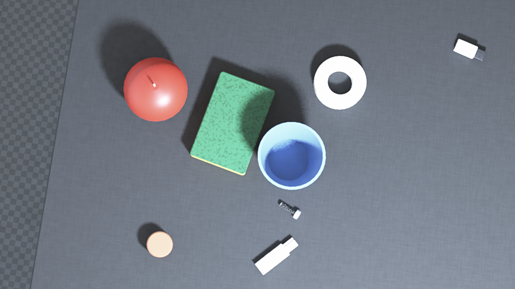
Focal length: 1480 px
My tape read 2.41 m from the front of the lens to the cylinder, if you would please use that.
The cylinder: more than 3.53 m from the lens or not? No
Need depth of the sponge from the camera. Approximately 2.43 m
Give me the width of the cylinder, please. Approximately 0.04 m
